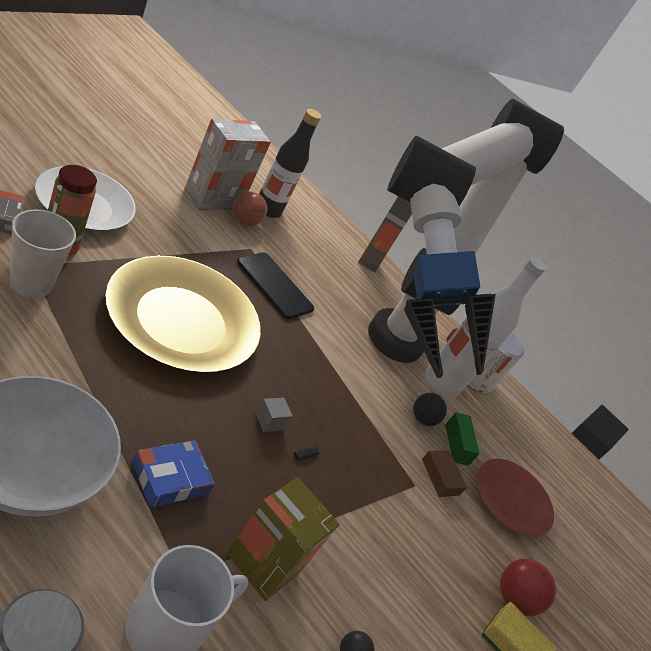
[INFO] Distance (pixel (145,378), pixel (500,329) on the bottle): 58.4 centimetres
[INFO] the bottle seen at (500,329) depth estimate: 127.8 centimetres
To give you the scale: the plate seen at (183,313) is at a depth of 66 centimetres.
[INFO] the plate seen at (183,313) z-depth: 66 centimetres
